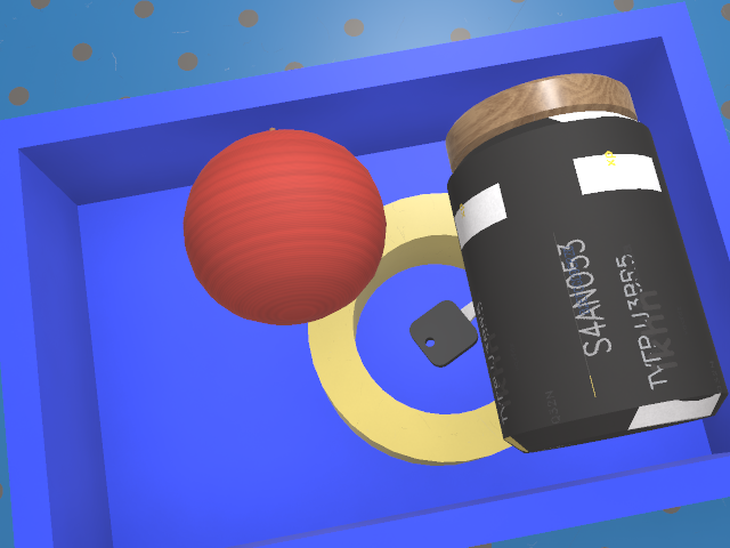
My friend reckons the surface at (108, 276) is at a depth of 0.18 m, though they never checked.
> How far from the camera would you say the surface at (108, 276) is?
0.411 m
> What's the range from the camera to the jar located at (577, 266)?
0.278 m
